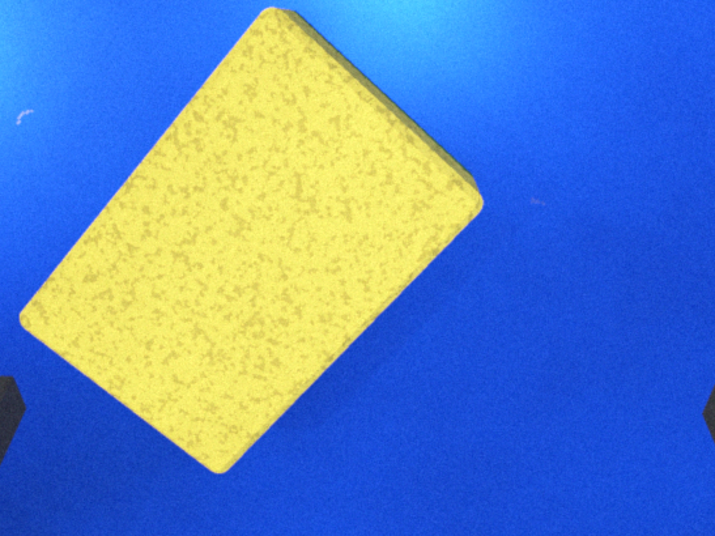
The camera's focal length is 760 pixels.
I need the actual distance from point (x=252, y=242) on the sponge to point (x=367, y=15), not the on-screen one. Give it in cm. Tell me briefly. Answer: The distance is about 6.5 cm.
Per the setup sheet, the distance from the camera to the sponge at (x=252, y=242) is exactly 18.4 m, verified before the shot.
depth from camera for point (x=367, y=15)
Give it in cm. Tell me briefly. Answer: Point (x=367, y=15) sits about 19.5 cm away.
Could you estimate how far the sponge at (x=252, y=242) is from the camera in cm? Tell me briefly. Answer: It looks closer to 18.4 cm, so I'd double-check that 18.4 m.
